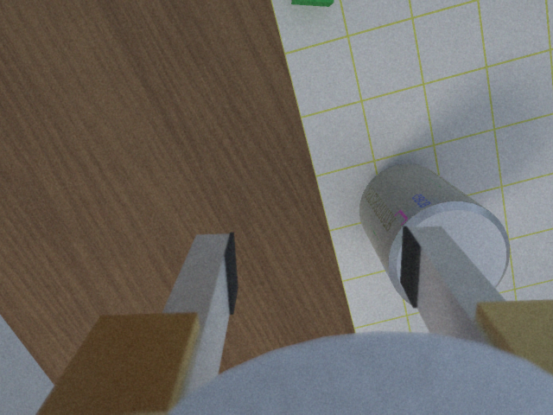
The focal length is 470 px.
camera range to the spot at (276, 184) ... 38 cm.
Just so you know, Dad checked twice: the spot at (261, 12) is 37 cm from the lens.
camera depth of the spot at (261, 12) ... 37 cm.
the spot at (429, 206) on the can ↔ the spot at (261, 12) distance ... 20 cm.
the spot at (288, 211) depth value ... 42 cm.
